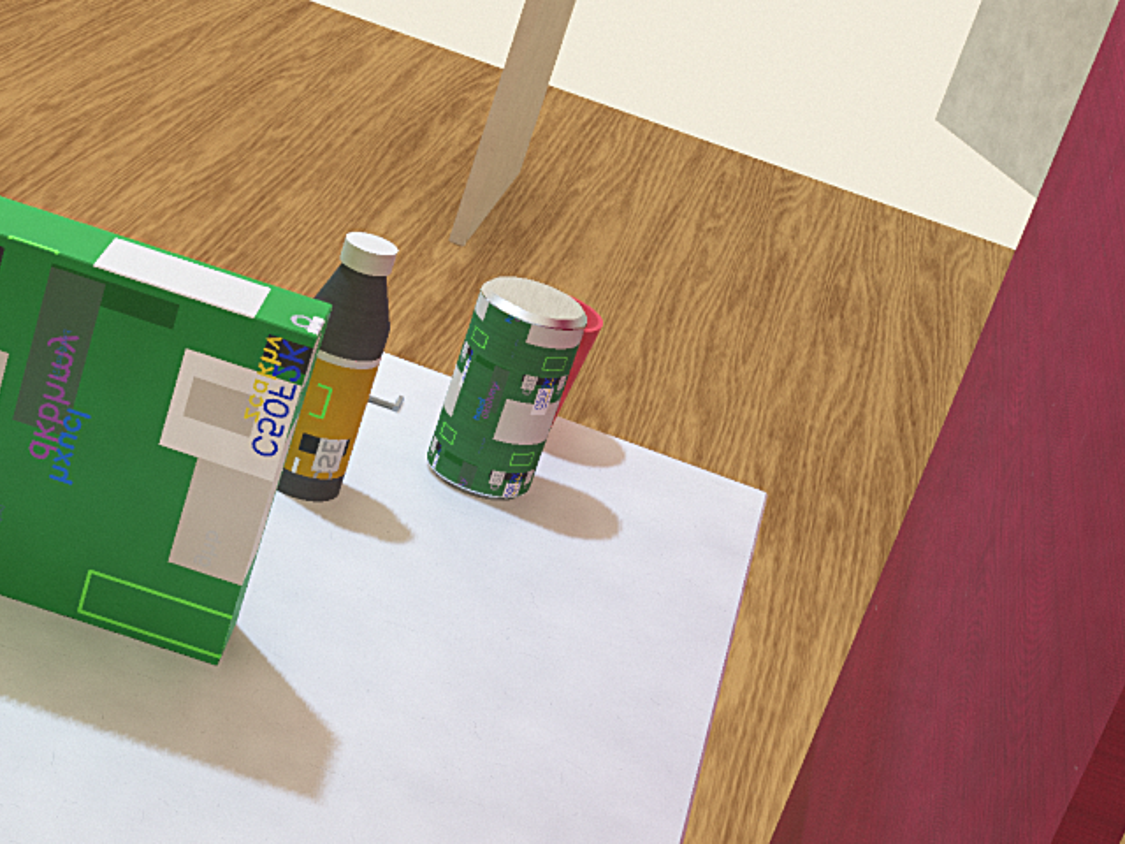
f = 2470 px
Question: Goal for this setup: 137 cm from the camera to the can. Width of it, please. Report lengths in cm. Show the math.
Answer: Distance ≈ 147.1 cm
Edge pixels: (453, 371), (555, 405)
Apparent size = √((555 - 453)² + (405 - 371)²) = 108 px
Real size = distance · apparent size / focal length = 147.1 · 108 / 2470 = 6.4 cm
